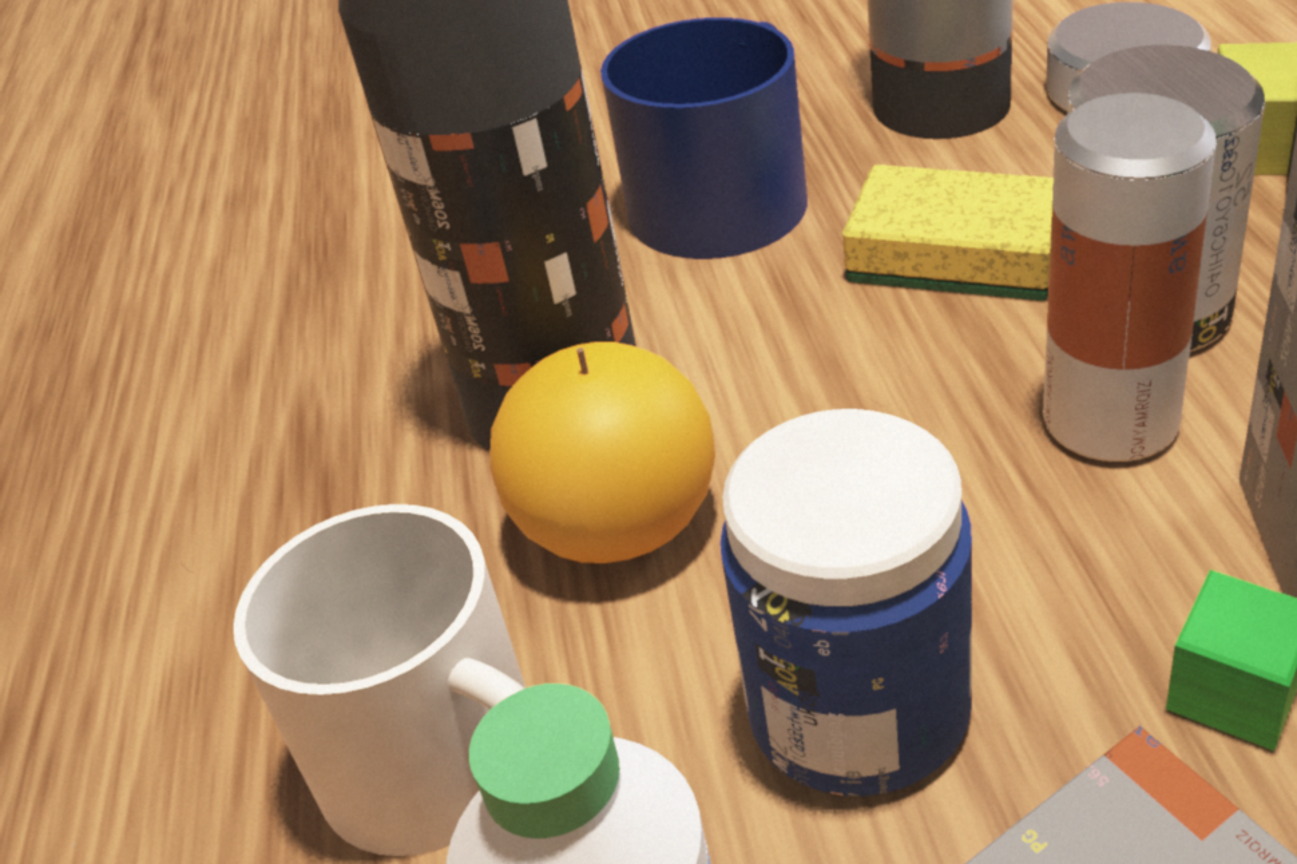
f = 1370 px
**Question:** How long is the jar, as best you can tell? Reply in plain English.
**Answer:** It measures roughly 116mm.

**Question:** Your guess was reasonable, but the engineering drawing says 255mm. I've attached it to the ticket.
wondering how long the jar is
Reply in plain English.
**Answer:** That's given as 255mm.

